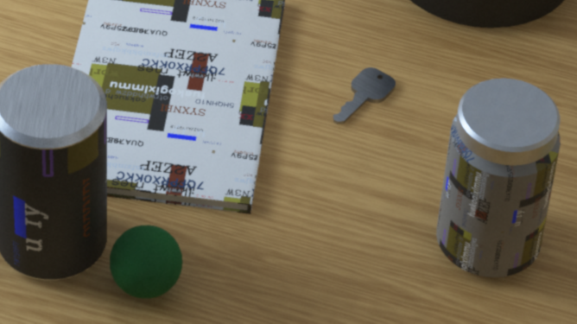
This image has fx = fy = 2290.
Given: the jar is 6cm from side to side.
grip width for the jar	6cm.
